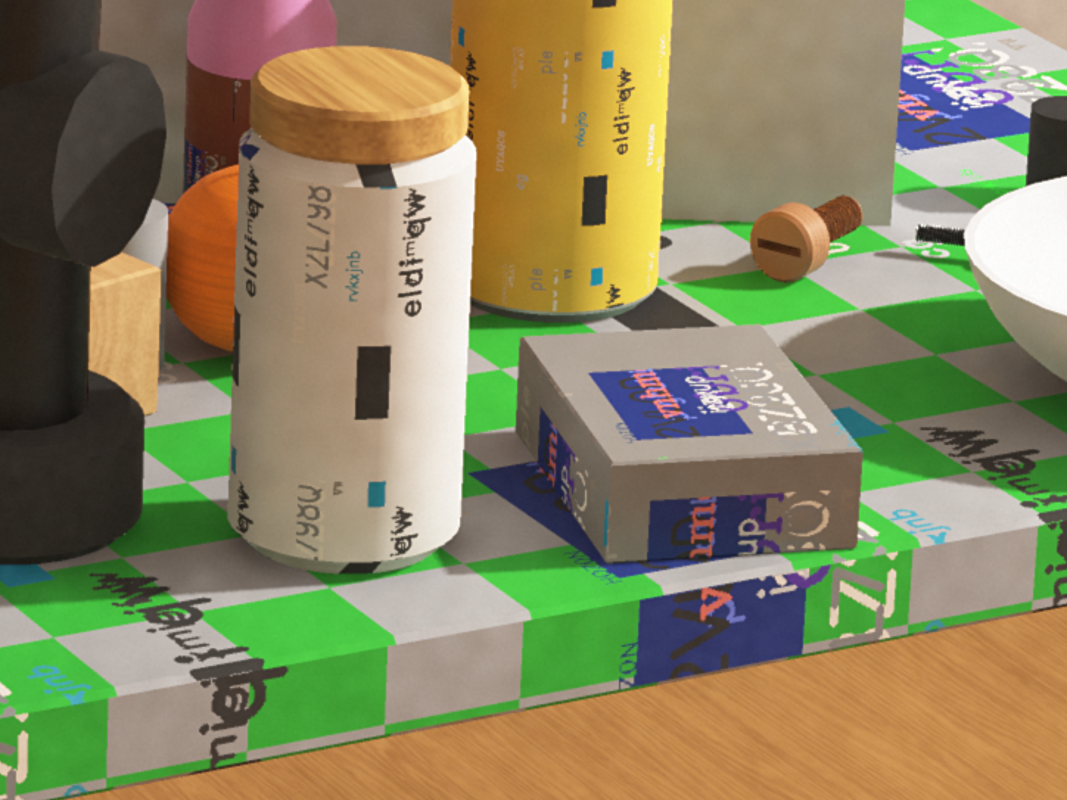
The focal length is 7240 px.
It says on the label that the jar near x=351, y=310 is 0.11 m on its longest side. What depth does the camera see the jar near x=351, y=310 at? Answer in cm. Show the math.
Physical size = 11.0 cm (as stated)
Edge pixels: (344, 573), (360, 48)
Size in pixels = sqrt((360 - 344)**2 + (573 - 48)**2) = 525 px
Distance = focal length * physical size / size in pixels = 7240 * 11.0 / 525 = 151.7 cm
